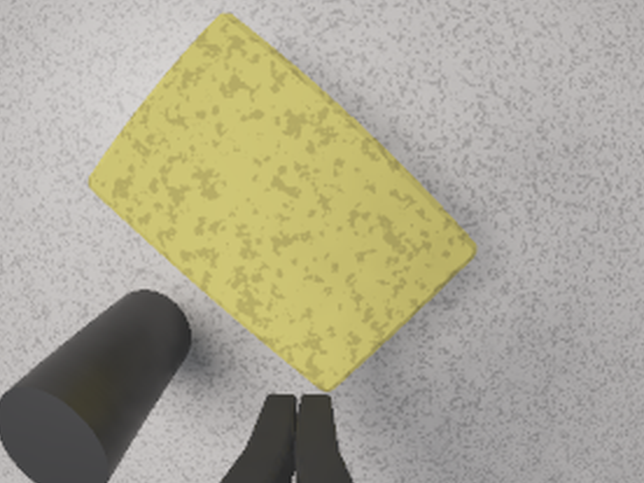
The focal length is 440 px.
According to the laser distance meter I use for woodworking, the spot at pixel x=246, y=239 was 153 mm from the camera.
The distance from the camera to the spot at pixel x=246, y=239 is 153 mm.
